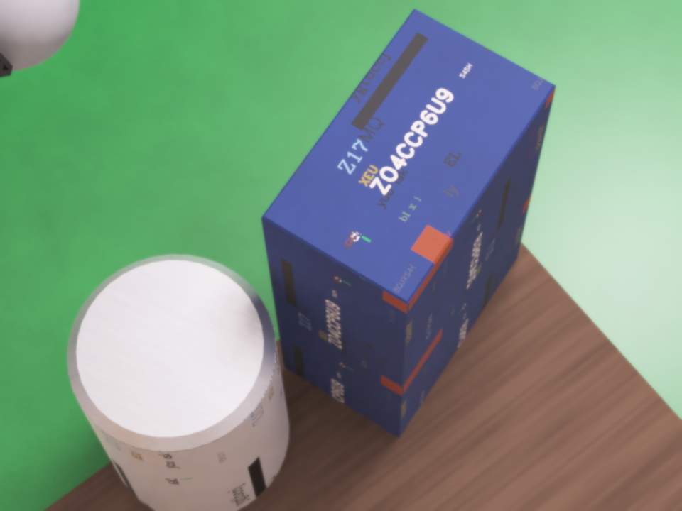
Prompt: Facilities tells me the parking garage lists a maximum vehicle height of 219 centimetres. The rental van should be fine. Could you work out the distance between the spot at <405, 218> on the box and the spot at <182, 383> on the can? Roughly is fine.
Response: Looks like 10 centimetres.

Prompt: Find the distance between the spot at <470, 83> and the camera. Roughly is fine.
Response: Looks like 54 centimetres.

